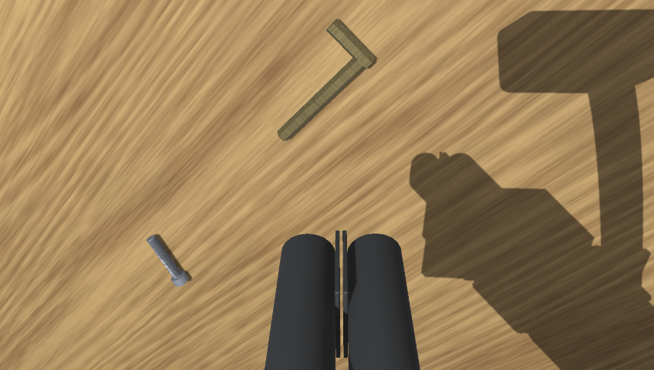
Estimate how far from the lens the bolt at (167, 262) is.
Approx. 29.3cm
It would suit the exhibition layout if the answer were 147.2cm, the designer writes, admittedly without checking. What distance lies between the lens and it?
Approx. 29.3cm
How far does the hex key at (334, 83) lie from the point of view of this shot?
Approx. 21.5cm
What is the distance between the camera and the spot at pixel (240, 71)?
Approx. 22.6cm
